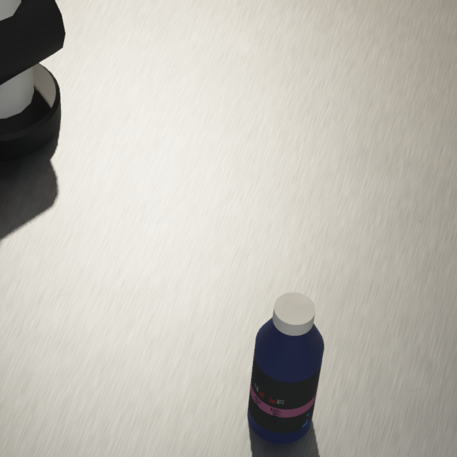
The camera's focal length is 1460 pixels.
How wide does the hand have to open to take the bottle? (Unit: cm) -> 5
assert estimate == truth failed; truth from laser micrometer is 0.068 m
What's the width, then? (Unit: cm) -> 6.8
